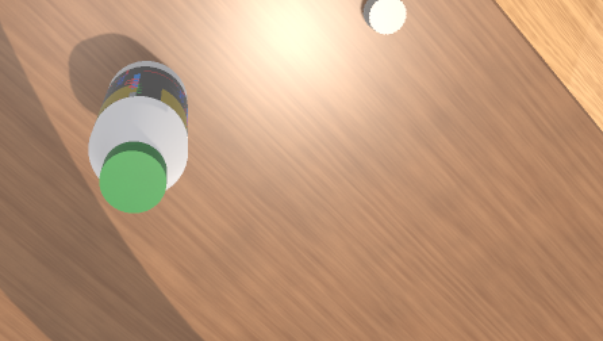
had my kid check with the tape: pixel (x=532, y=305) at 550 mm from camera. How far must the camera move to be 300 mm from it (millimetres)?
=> 250 mm
